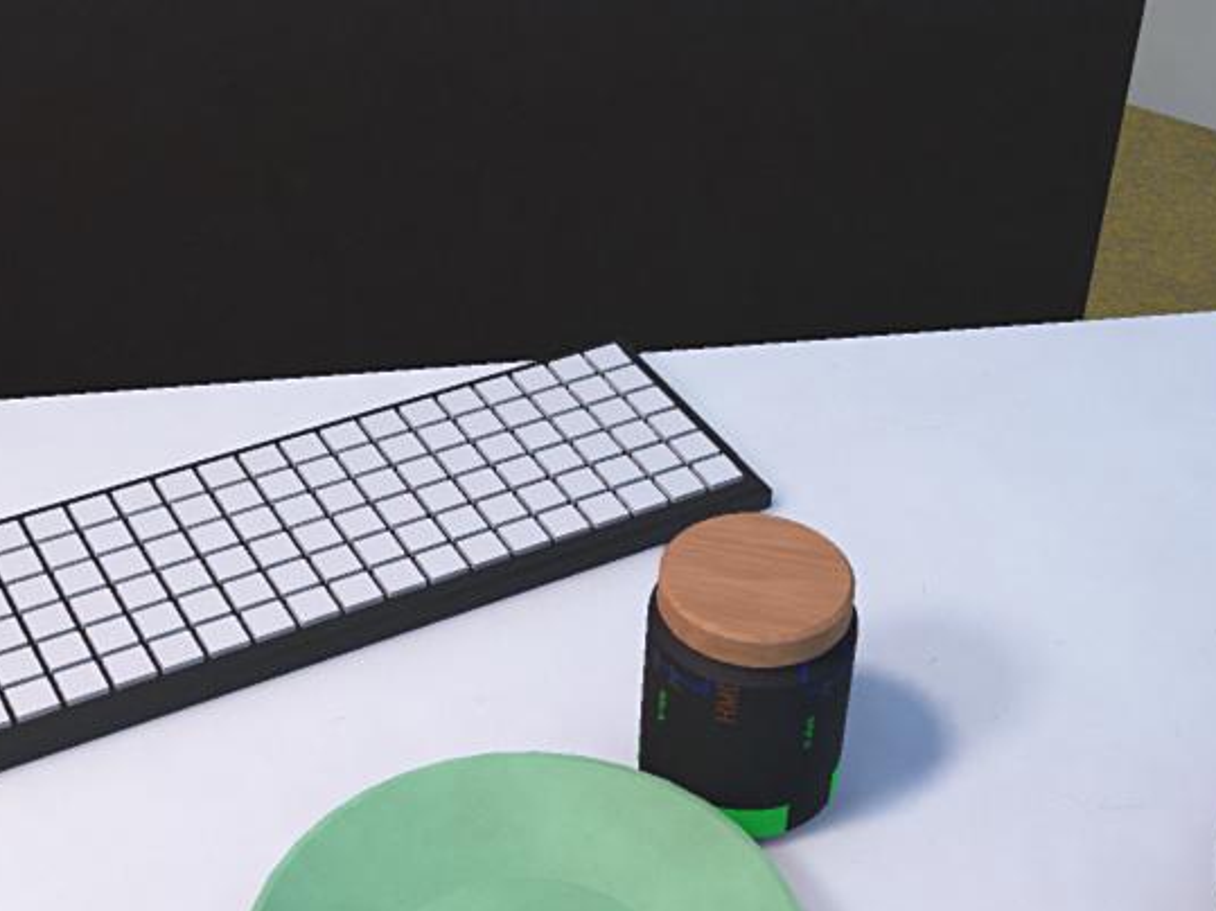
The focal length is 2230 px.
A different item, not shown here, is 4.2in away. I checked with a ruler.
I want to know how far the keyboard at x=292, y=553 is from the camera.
35.8in.
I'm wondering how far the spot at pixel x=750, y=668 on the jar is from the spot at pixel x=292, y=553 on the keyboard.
9in.
